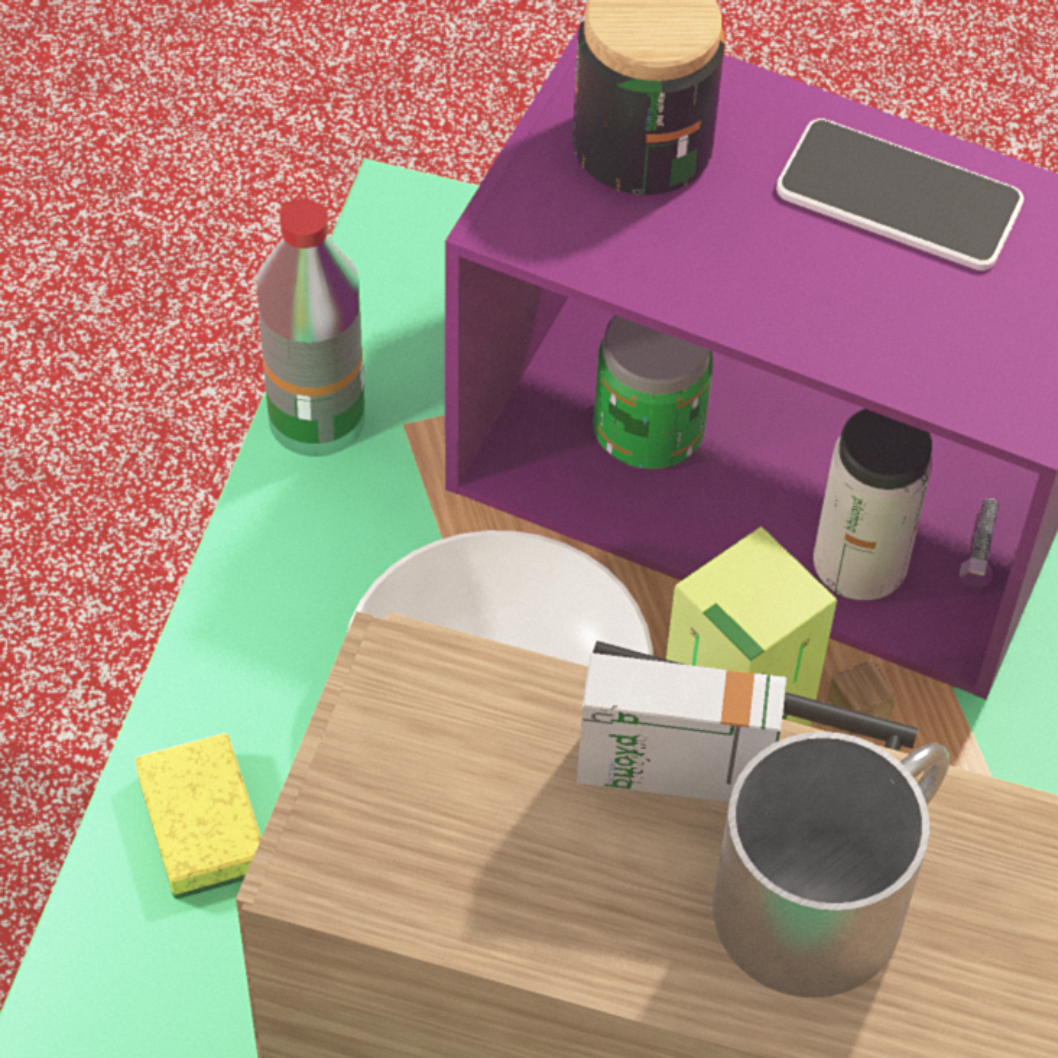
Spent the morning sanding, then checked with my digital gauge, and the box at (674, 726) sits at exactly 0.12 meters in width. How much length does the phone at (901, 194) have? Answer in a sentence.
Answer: The span of the phone at (901, 194) along its longest direction is 0.2 meters.
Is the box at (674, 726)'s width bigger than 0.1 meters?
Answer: yep
